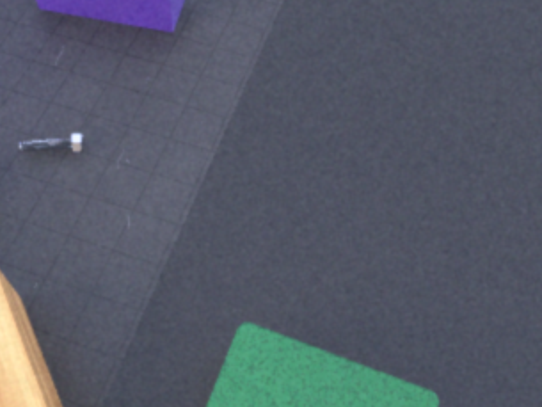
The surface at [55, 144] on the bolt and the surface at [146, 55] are 72 millimeters apart.
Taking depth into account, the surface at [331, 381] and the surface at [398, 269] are 76 millimeters apart.
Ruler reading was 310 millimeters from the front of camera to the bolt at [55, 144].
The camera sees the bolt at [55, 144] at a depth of 310 millimeters.
